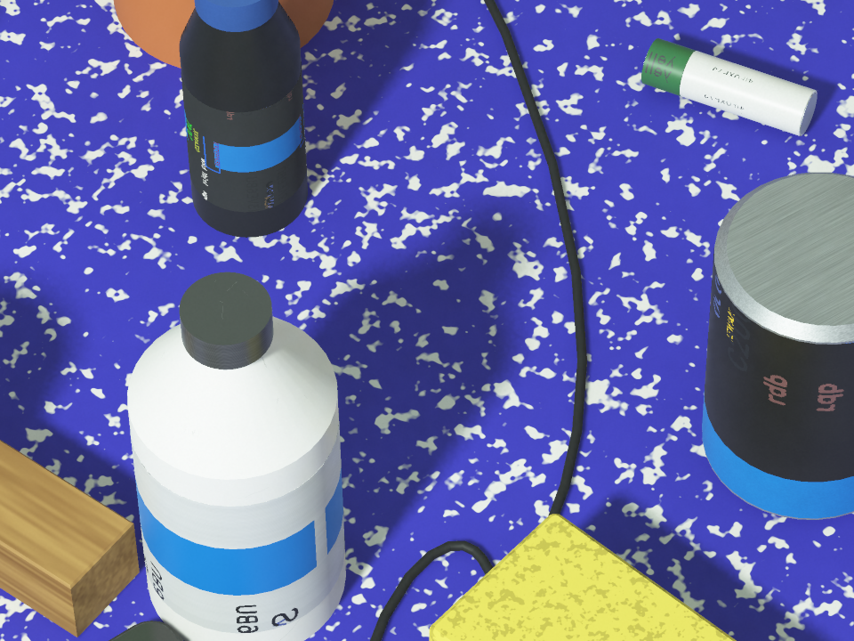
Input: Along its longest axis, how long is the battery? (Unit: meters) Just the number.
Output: 0.07
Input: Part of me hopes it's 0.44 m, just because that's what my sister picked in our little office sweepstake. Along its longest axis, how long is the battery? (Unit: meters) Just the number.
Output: 0.07
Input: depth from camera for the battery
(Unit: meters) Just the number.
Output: 1.58
